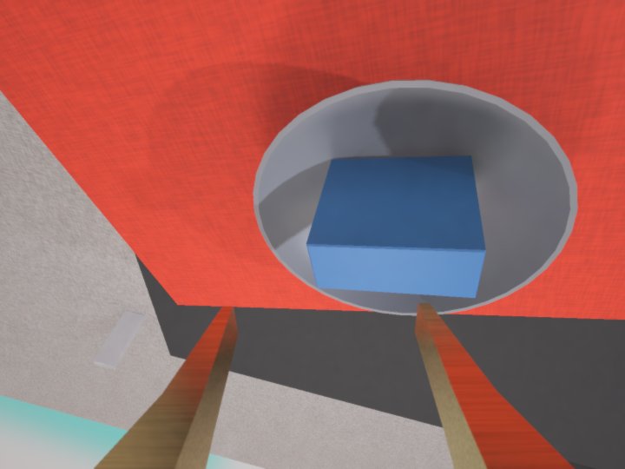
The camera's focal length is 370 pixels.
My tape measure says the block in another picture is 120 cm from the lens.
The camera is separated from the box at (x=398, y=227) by 19 cm.
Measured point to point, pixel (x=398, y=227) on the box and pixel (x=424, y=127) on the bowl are 7 cm apart.
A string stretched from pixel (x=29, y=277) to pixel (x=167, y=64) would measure 218 cm.
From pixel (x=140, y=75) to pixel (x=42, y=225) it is 165 cm.
